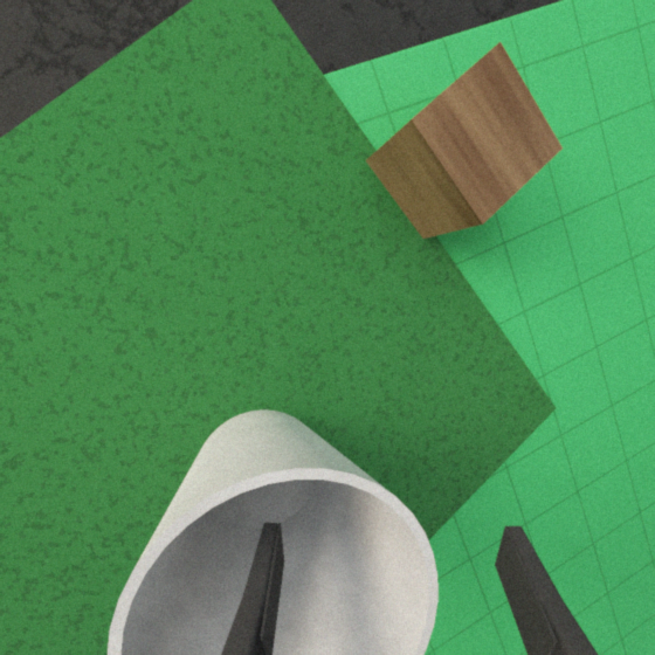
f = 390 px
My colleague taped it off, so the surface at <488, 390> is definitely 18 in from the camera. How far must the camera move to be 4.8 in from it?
13.2 in.
